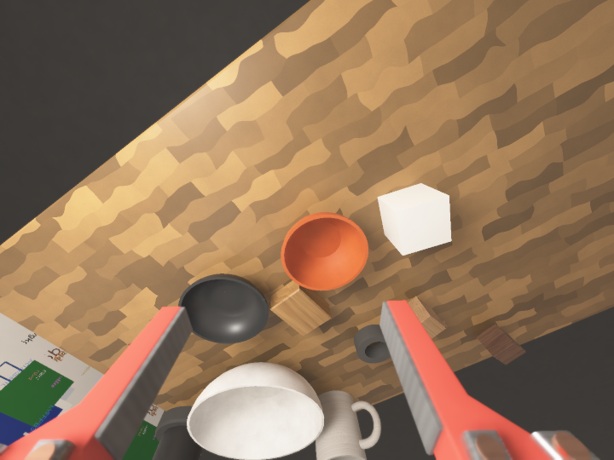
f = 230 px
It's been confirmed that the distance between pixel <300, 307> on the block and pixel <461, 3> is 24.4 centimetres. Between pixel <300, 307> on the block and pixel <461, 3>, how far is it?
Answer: I get 24.4 centimetres.
